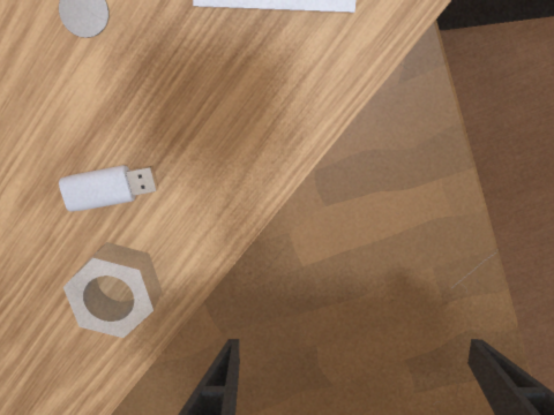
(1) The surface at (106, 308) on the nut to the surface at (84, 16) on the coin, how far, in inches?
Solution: 5.5 inches
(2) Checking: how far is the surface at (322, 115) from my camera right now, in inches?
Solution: 9 inches
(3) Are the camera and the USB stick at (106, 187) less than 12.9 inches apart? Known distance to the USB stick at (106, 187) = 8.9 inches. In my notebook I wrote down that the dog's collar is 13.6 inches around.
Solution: yes
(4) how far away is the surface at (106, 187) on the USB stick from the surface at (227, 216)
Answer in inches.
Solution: 2.3 inches
